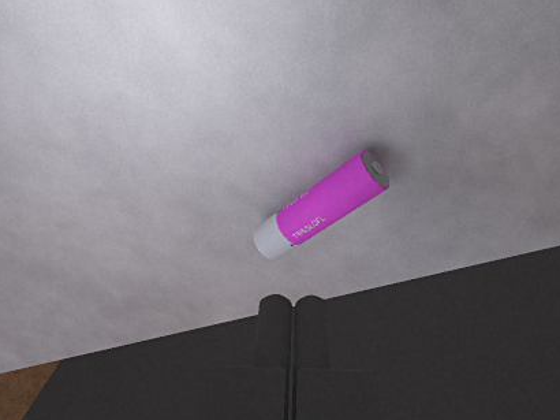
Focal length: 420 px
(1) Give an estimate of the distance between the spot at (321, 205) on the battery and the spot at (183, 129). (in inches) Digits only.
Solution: 2.6
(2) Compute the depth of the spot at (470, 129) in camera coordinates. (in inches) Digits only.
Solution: 6.2
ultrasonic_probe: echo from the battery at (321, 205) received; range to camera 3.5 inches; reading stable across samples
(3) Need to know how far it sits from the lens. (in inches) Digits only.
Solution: 3.5
